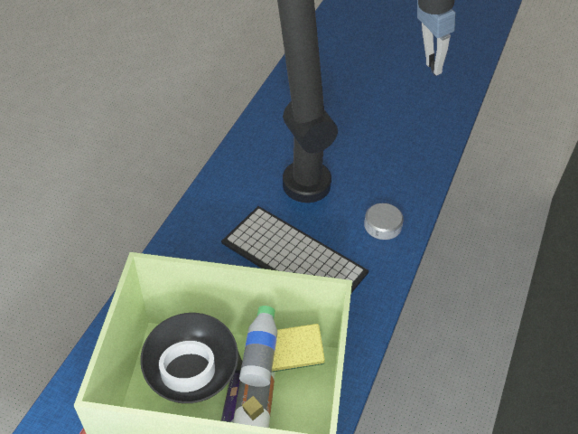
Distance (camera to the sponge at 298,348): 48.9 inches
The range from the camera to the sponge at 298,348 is 48.9 inches.
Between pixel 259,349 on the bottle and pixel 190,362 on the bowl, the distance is 5.4 inches.
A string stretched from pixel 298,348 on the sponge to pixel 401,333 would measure 47.4 inches.
